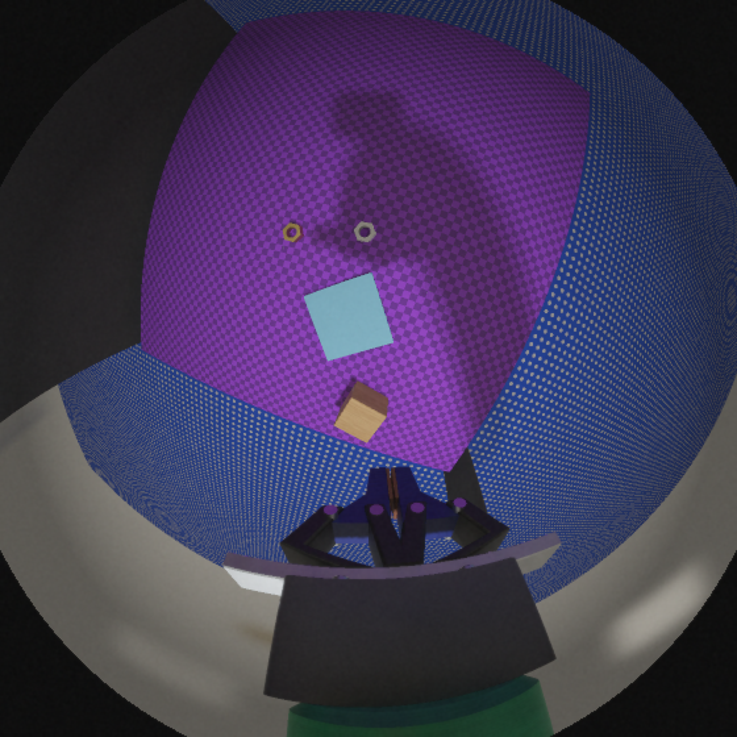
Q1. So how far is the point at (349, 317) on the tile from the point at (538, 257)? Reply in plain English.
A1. About 30 cm, straight-line.

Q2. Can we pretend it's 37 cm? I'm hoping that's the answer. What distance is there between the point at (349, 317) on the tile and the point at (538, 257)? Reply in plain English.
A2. ~30 cm

